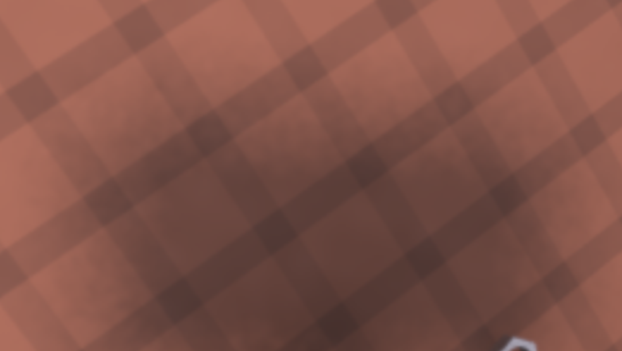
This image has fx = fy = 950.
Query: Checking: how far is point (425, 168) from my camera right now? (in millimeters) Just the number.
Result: 210
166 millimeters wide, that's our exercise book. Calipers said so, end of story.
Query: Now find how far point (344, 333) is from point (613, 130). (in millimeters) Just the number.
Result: 81
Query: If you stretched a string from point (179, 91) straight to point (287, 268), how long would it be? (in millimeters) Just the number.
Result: 43
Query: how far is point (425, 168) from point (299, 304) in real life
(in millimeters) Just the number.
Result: 41
